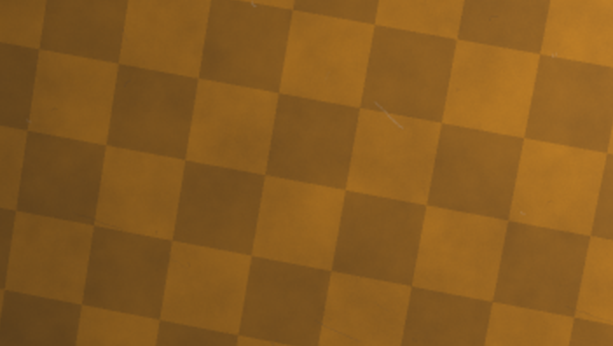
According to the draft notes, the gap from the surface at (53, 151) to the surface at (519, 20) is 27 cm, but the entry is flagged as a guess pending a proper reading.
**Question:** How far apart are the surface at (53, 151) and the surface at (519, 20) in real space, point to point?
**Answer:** ~28 cm

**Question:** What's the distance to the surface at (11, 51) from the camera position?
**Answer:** ~45.6 cm

